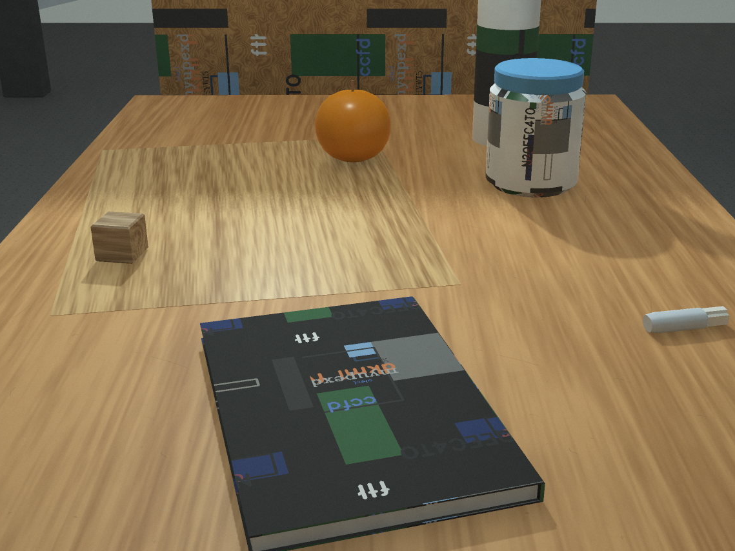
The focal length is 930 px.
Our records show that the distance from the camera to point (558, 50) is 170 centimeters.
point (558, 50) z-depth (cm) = 170
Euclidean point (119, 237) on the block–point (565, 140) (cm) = 48.7
